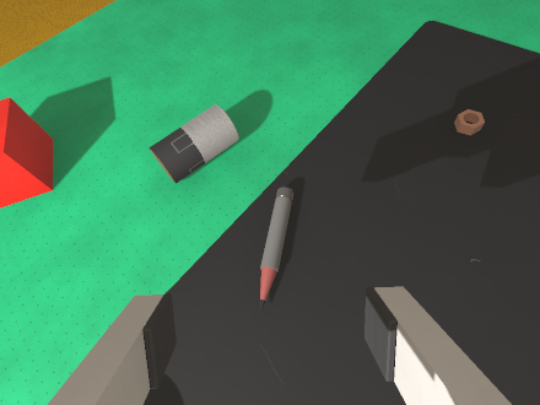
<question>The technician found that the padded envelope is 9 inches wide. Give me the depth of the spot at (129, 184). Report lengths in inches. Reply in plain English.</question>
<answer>It's 10.8 inches away.</answer>
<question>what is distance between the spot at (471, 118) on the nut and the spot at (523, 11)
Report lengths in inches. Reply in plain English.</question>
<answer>About 5.9 inches, straight-line.</answer>
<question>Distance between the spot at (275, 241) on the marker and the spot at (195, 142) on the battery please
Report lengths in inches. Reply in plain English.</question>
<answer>My estimate is 3.7 inches.</answer>
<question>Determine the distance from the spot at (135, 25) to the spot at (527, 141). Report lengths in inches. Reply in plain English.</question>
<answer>About 15.8 inches apart.</answer>
